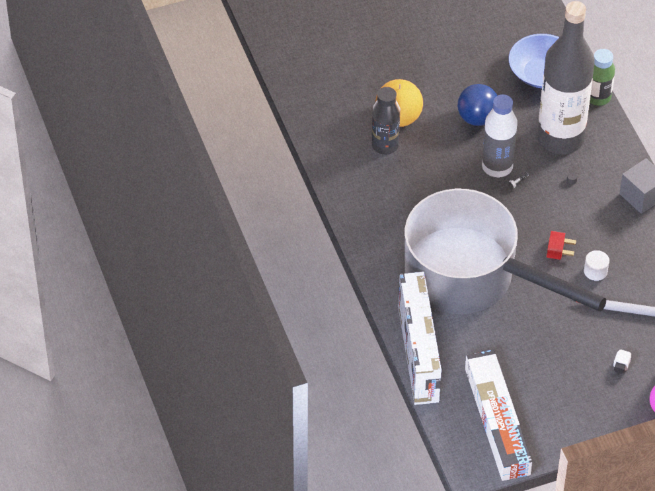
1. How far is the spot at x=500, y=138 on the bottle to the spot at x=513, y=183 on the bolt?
approx. 0.09 m
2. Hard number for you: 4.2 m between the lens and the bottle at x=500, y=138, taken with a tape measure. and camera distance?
4.2 m
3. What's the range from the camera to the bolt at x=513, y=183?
approx. 4.25 m
